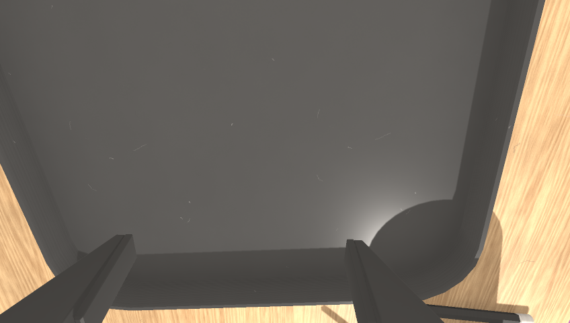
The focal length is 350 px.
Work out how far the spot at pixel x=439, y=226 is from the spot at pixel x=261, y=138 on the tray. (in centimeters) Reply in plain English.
About 13.6 cm.

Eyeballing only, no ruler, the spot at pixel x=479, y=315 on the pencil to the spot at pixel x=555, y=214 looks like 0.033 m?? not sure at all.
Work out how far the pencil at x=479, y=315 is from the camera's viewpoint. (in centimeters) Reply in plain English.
Around 27 cm.

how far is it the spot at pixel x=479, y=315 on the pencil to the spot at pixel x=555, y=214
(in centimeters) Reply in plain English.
My estimate is 9.5 cm.

